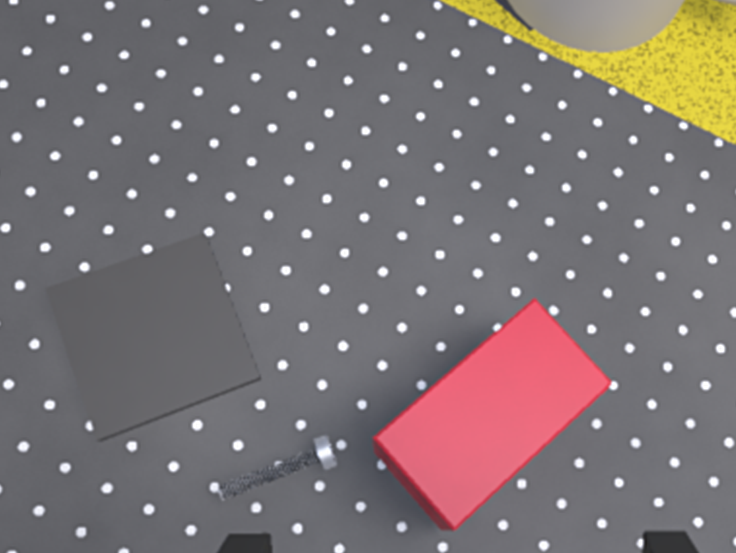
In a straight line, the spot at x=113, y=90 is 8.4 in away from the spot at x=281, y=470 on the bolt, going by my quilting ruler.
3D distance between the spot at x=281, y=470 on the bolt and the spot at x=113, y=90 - 8.4 in
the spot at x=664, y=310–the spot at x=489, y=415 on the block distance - 5.4 in
